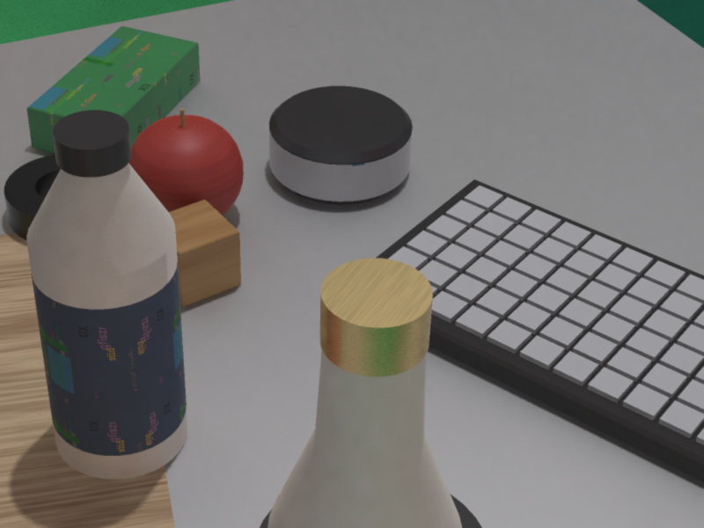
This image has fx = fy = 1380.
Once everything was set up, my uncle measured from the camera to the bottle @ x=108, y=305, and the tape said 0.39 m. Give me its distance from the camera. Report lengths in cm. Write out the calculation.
Distance ≈ 39.0 cm (as stated)
So the depth is 39.0 cm.
